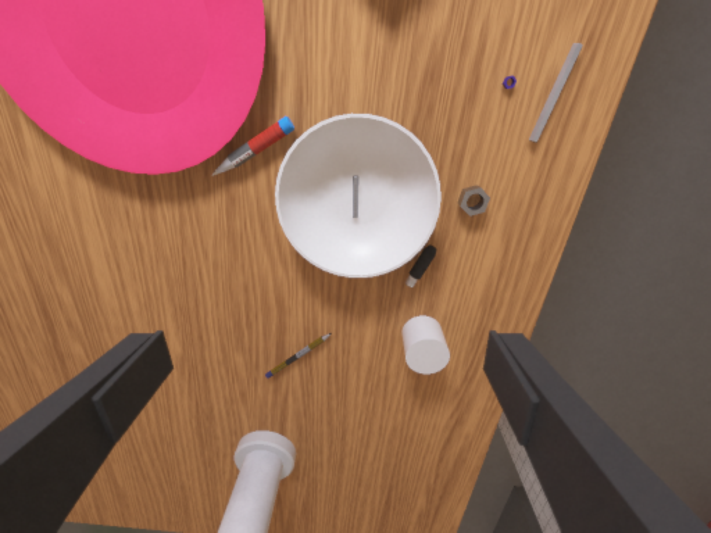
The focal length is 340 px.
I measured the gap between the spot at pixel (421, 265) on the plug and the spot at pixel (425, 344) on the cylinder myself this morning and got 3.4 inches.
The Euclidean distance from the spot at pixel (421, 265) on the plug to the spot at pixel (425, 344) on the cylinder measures 3.4 inches.
